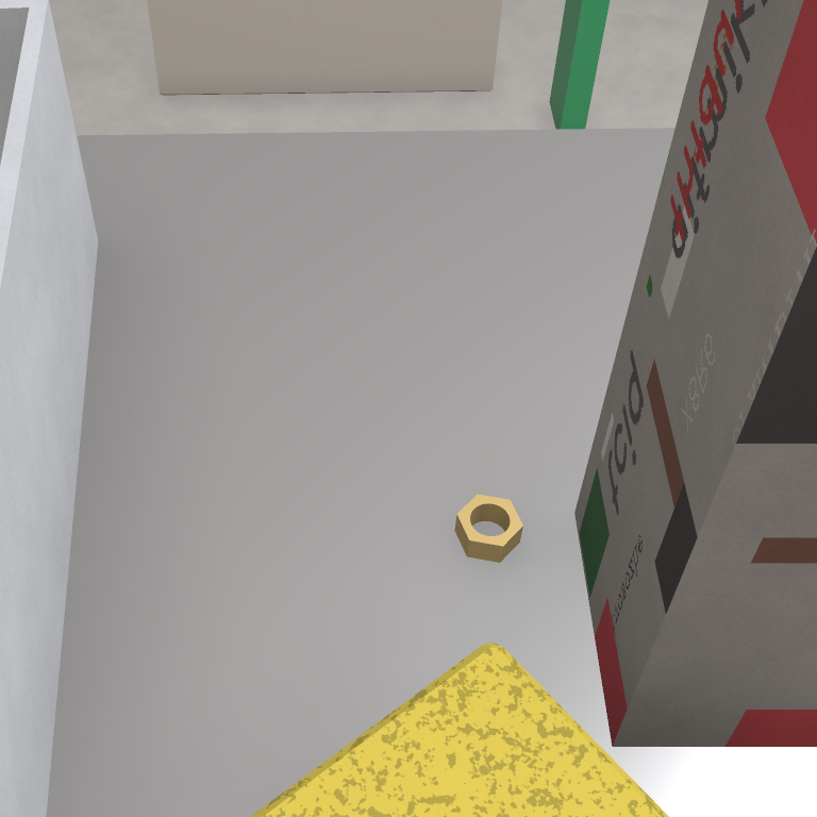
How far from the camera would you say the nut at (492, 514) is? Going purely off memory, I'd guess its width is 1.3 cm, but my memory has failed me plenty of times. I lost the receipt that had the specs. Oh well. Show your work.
True size ≈ 1.4 cm
Edges: (455, 522), (520, 533)
Apparent size = sqrt((520 - 455)^2 + (533 - 522)^2) = 66 px
Focal length ≈ 1170 px
Distance = focal length * true size / apparent size = 1170 * 1.4 / 66 = 24.8 cm
